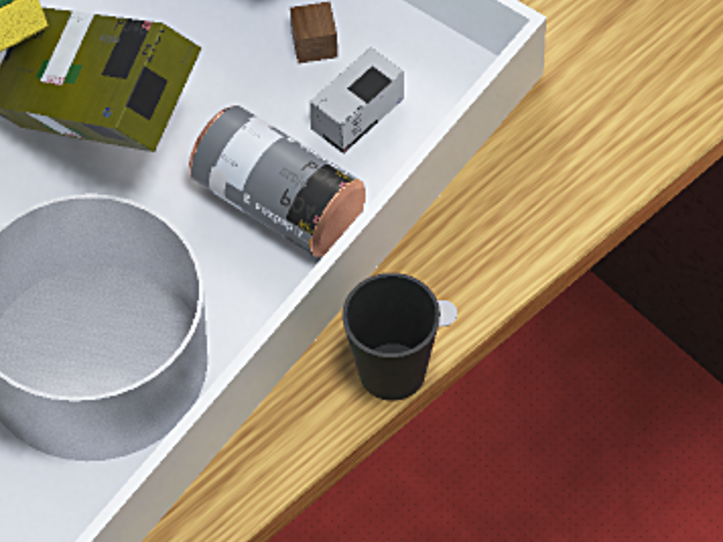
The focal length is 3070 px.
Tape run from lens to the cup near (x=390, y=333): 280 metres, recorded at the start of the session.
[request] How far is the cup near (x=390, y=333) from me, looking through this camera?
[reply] It looks closer to 2.25 metres, so I'd double-check that 280 metres.
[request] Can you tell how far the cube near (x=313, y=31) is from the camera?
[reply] 2.37 metres
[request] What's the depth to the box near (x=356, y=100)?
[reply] 2.33 metres
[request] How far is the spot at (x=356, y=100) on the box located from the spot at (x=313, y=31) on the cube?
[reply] 0.08 metres
